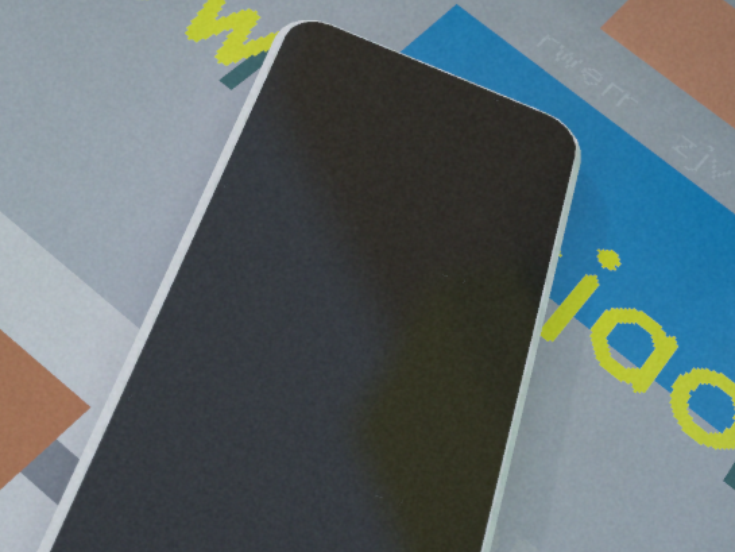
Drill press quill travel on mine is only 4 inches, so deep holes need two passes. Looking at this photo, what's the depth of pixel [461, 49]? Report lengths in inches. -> That's 12 inches.
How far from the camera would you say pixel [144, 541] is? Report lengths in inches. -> Roughly 8.3 inches from the viewpoint.
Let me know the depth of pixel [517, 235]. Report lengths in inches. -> 10.6 inches or so.
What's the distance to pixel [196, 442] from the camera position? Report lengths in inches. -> It's 8.8 inches away.
